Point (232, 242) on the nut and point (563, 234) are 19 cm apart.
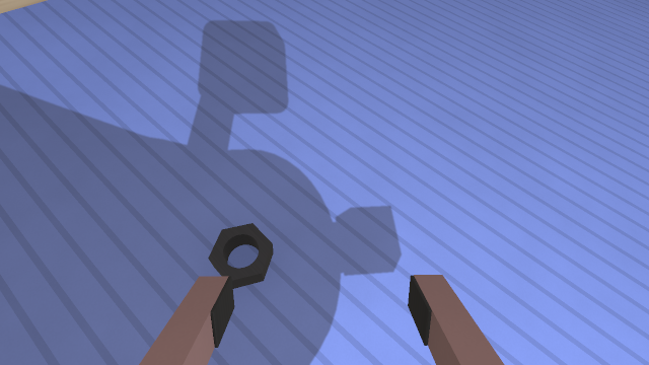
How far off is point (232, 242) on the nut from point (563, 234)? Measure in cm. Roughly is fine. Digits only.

19

